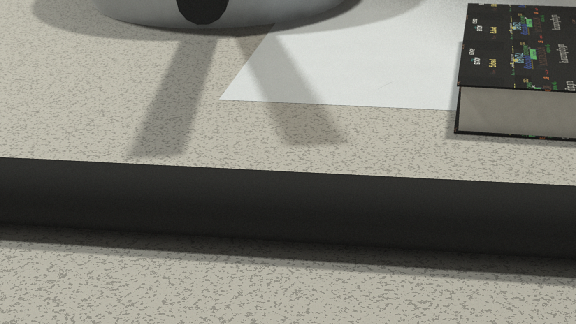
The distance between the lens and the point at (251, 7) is 54.1 cm.
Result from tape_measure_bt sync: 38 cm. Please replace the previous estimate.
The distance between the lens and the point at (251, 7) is 38 cm.
